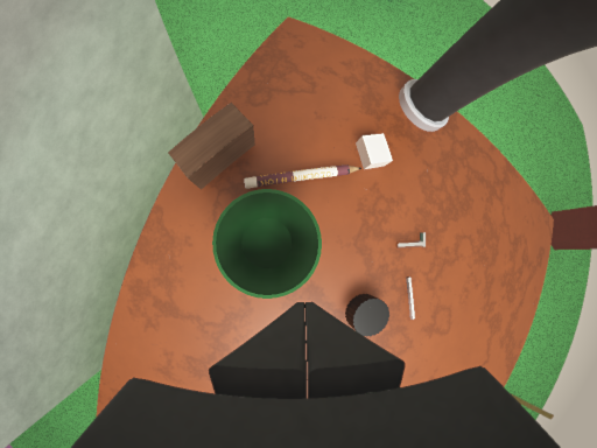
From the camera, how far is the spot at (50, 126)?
The spot at (50, 126) sits about 26.2 cm away.
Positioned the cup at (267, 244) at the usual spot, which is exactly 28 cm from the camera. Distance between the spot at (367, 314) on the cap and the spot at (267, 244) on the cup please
I get 14.7 cm.
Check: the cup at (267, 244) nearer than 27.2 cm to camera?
No
